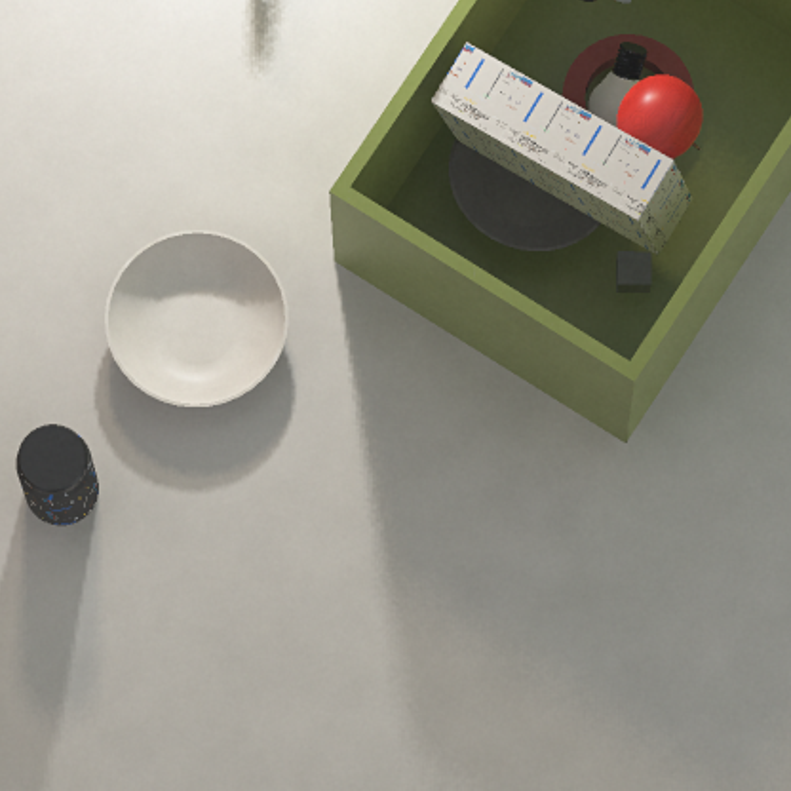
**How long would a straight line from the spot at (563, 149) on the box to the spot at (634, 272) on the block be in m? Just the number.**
0.21

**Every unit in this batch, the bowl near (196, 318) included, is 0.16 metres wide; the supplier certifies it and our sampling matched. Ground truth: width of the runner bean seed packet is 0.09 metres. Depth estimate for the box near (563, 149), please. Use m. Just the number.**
4.62

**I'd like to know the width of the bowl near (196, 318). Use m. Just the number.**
0.16

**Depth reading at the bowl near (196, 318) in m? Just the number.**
4.8

